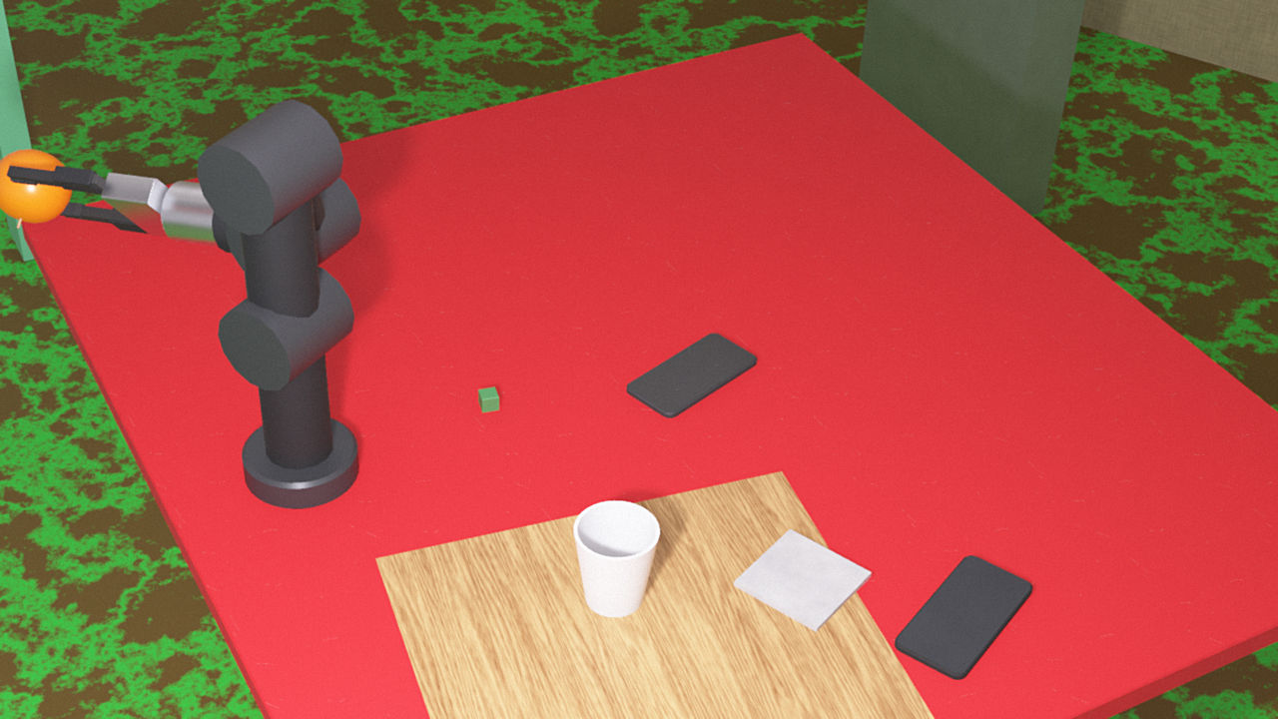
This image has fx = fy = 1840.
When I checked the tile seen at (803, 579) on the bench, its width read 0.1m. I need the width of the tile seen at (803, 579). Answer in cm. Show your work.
True size ≈ 10.0 cm (given)
So the width is 10.0 cm.
